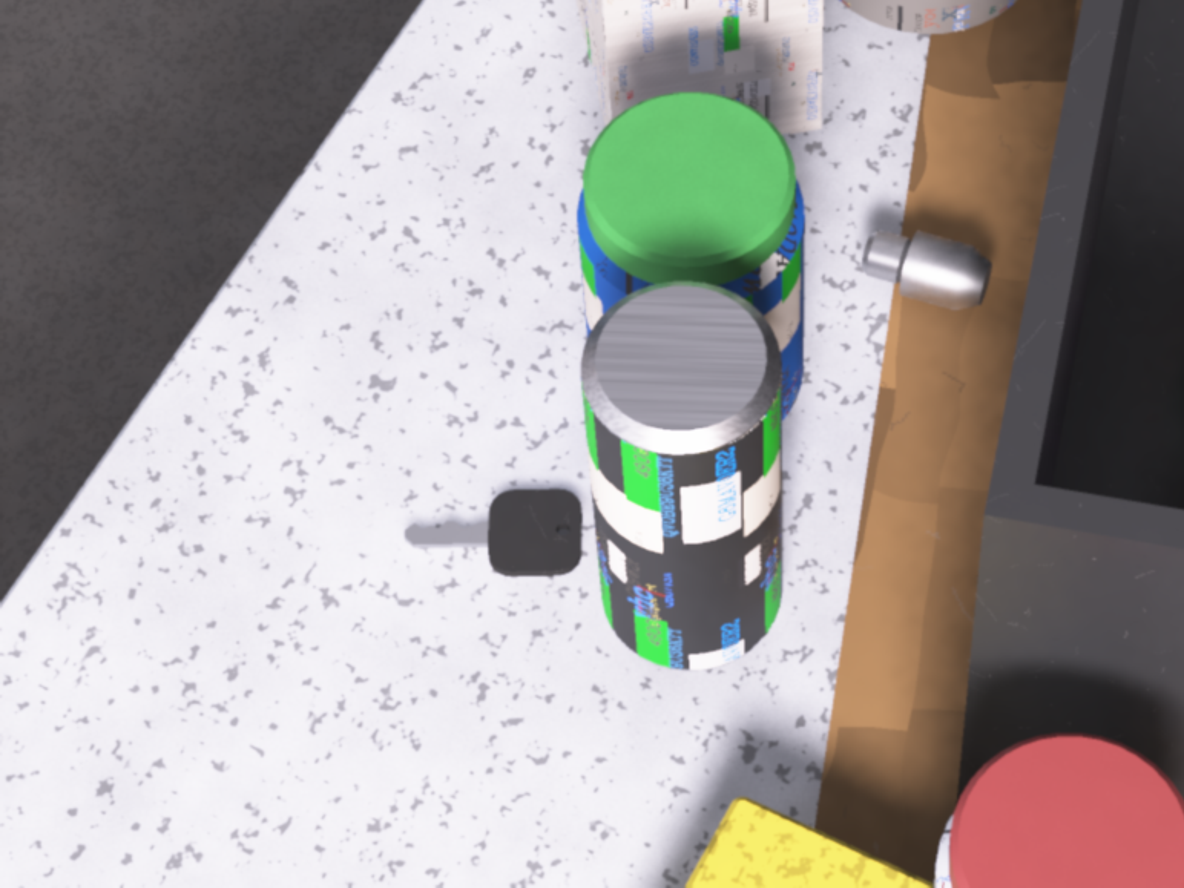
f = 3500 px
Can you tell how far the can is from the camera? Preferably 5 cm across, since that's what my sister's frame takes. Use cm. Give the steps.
Real size ~ 5.1 cm
Edge pixels: (591, 476), (781, 476)
Size in the image = 781 - 591 = 190 px
Depth = focal length * real size / size in the image = 3500 * 5.1 / 190 = 93.9 cm
